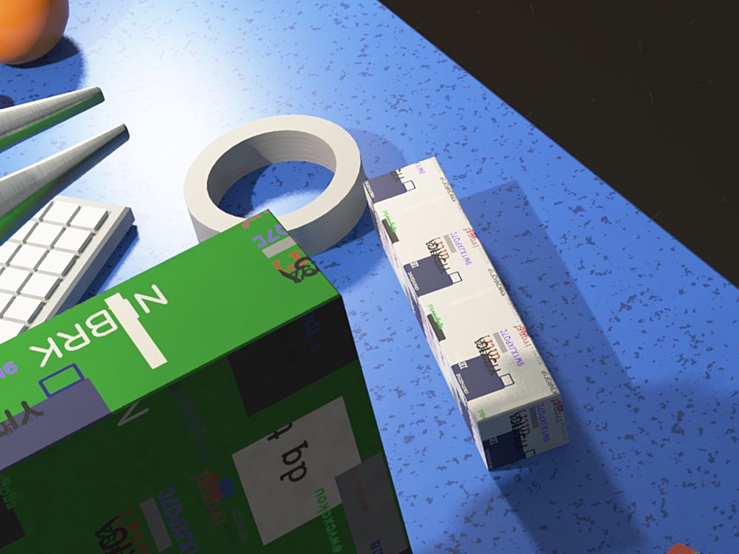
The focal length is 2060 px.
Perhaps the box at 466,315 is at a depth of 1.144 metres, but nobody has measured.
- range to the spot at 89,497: 0.739 metres
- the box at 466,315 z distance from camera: 1.044 metres
